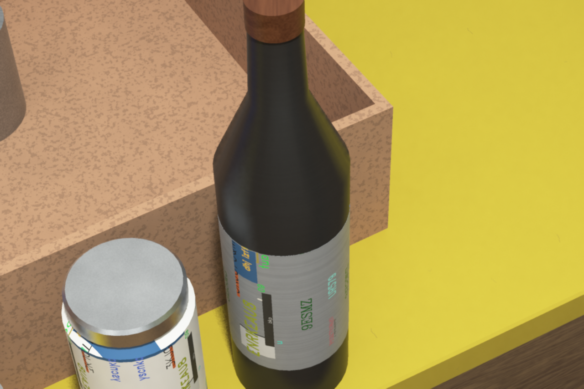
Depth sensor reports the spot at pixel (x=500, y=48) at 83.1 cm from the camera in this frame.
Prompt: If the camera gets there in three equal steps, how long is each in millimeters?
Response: 277 millimetres.

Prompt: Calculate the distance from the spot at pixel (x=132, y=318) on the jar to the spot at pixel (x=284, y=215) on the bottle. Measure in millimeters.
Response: ~81 millimetres.

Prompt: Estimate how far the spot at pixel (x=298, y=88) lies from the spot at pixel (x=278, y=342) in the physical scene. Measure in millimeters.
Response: ~149 millimetres.

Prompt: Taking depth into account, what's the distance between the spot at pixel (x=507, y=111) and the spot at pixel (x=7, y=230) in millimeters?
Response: ~317 millimetres.

